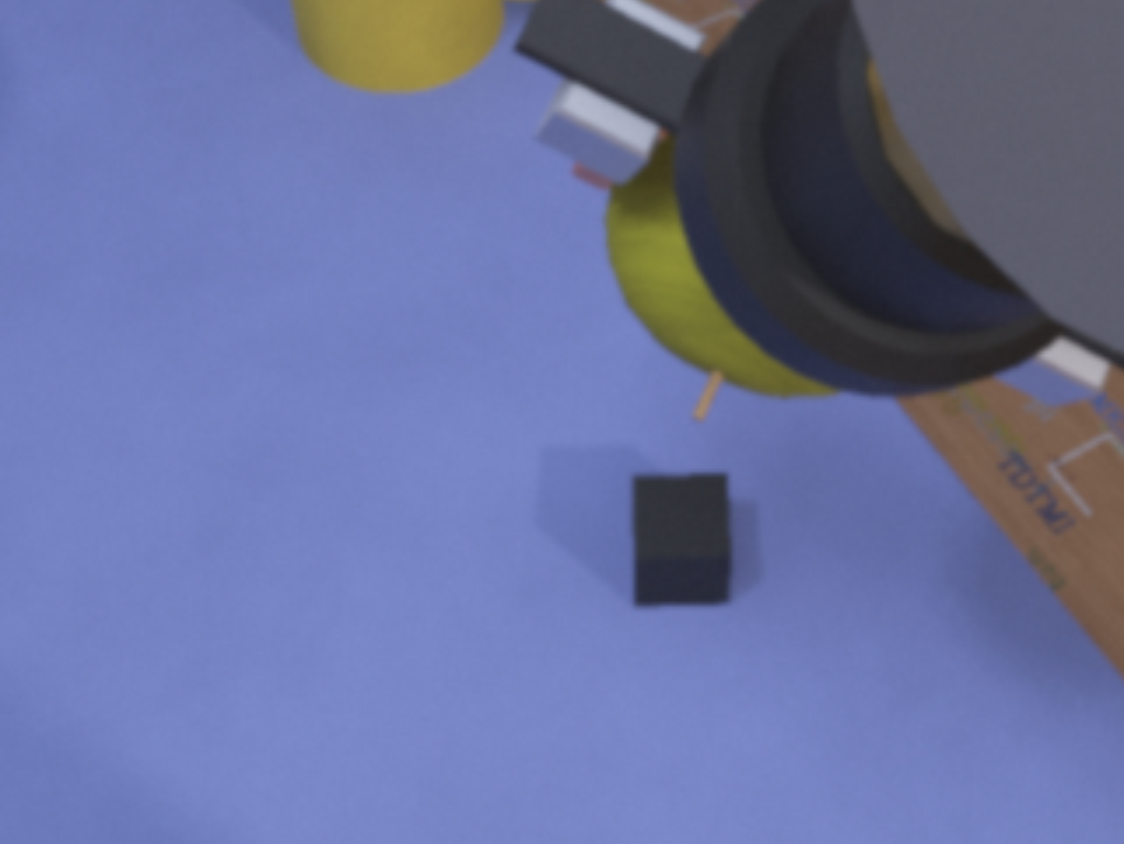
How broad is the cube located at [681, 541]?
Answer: It measures about 2.9 cm.
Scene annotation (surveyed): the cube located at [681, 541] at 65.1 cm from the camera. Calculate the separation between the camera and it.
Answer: 65.1 cm, going by the figure you gave.
